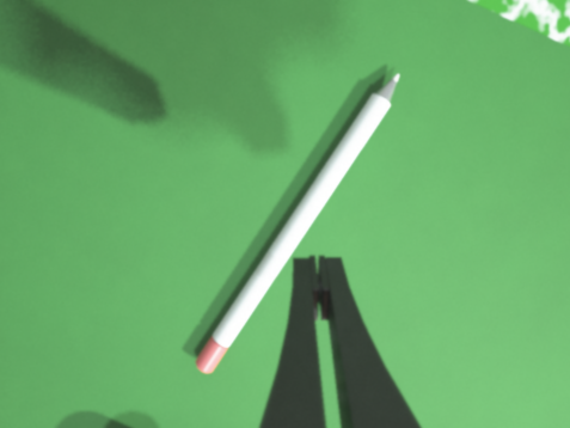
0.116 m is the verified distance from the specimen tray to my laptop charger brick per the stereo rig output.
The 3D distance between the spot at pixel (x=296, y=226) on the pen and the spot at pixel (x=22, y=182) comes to 0.107 m.
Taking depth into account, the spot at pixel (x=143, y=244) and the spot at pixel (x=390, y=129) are 0.114 m apart.
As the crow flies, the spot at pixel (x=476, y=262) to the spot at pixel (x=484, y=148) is 0.054 m.
